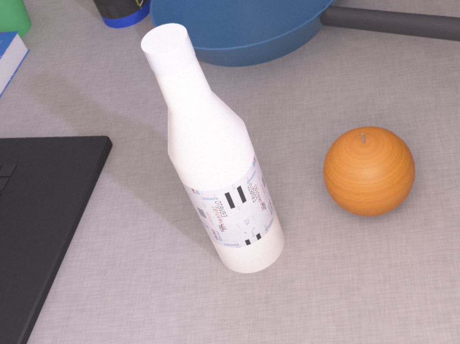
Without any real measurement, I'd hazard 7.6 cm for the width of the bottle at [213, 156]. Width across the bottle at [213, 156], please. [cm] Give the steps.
Distance from the camera ≈ 45.9 cm
Edge pixels: (173, 165), (246, 130)
Apparent size = √((246 - 173)² + (165 - 130)²) = 81 px
Focal length ≈ 640 px
True size = distance from the camera × apparent size / focal length = 45.9 × 81 / 640 = 5.8 cm
